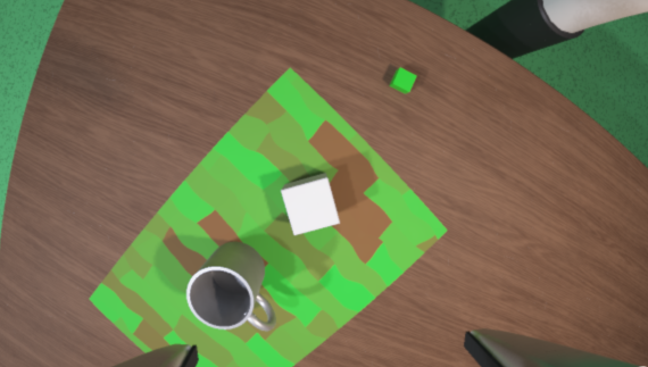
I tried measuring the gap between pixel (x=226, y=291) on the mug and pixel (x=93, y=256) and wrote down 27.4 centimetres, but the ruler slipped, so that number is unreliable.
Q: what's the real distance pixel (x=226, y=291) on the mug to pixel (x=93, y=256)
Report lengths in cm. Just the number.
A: 20
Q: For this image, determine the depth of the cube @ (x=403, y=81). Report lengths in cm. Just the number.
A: 40.1
